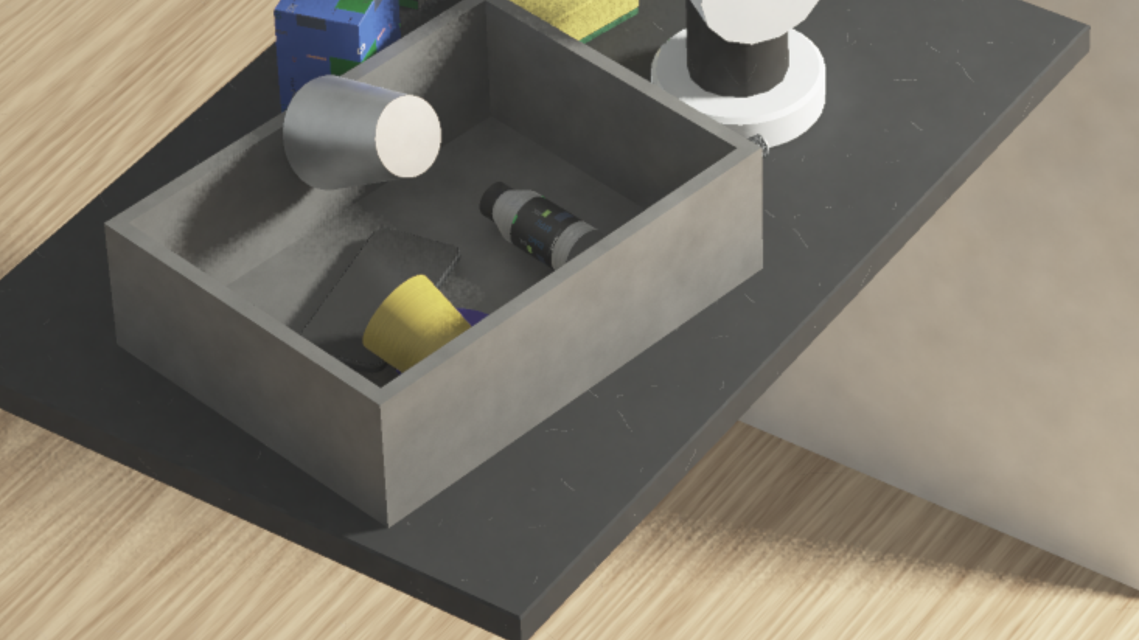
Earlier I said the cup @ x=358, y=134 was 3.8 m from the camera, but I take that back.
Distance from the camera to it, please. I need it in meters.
The camera is 3.96 m from the cup @ x=358, y=134.
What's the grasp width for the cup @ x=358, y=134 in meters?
roughly 0.08 m
